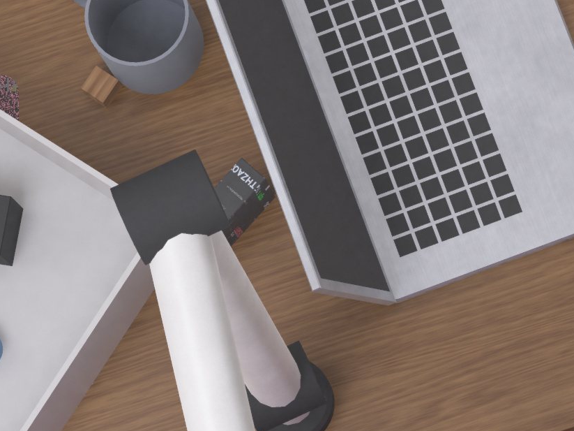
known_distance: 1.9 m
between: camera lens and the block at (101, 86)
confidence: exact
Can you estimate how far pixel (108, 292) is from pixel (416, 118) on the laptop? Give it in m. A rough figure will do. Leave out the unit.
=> 0.2
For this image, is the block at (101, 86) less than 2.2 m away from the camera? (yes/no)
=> yes
